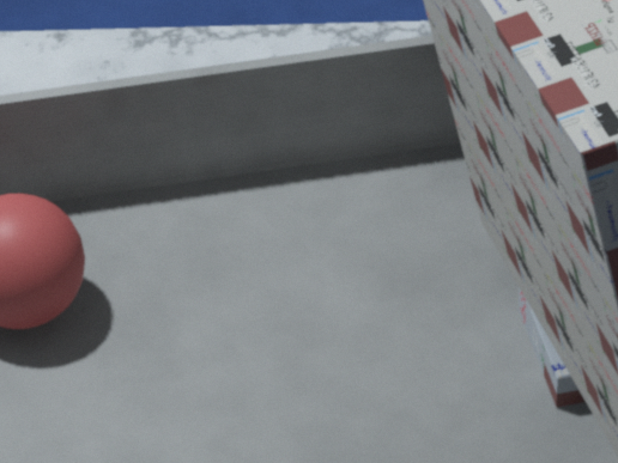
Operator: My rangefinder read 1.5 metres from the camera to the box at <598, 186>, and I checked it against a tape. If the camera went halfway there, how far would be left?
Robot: Going by the figure you gave, it's 0.75 metres.
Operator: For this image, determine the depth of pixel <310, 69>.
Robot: The camera is 1.88 metres from pixel <310, 69>.
